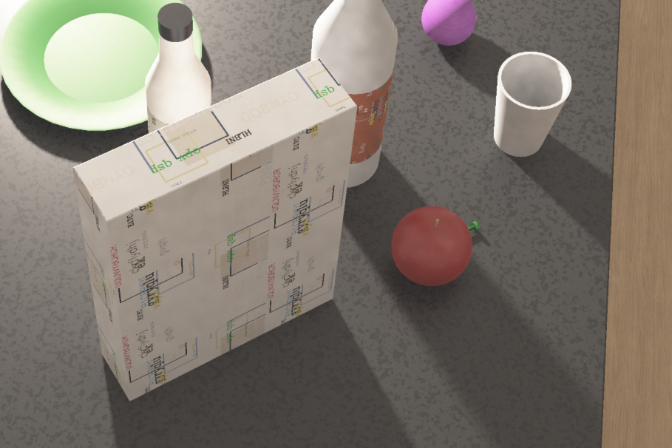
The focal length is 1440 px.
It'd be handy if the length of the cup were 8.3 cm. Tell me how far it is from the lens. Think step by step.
Actual size: about 10.5 cm
Opposite edges: (529, 155), (536, 51)
Size in the image = sqrt((536 - 529)^2 + (155 - 51)^2) = 104 px
Depth = focal length * actual size / size in the image = 1440 * 10.5 / 104 = 145.4 cm
